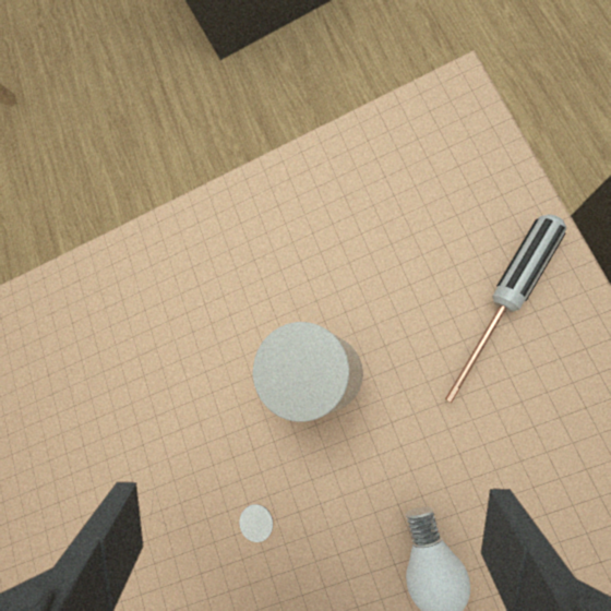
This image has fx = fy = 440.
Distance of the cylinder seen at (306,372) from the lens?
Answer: 228 millimeters.
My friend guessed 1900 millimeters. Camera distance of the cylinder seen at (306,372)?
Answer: 228 millimeters.
